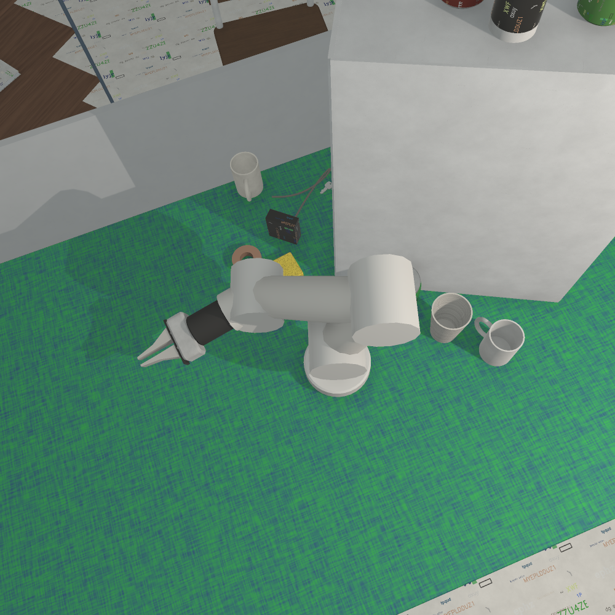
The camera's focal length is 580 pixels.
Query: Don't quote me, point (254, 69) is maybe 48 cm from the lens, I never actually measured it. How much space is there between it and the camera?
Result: I'd say 142.9 cm.
